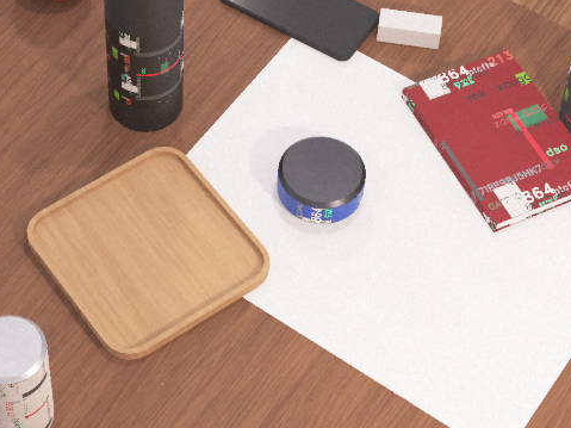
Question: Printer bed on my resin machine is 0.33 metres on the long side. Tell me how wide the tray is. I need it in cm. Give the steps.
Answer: Depth ≈ 168.5 cm
Endpoints: (68, 298), (226, 202)
Size in pixels = sqrt((226 - 68)^2 + (298 - 202)^2) = 185 px
Focal length ≈ 1770 px
Actual size = depth * size in pixels / focal length = 168.5 * 185 / 1770 = 17.6 cm
